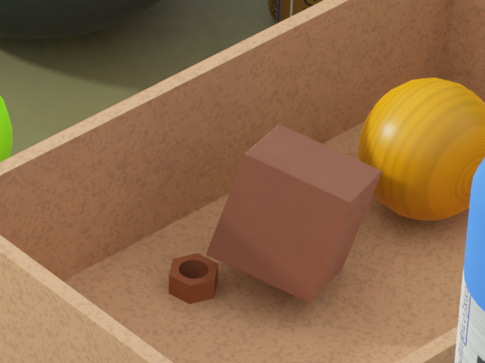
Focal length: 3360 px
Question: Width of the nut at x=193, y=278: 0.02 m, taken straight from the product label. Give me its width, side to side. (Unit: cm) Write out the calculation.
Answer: True size = 2.0 cm (from the question)
Answer: 2.0 cm
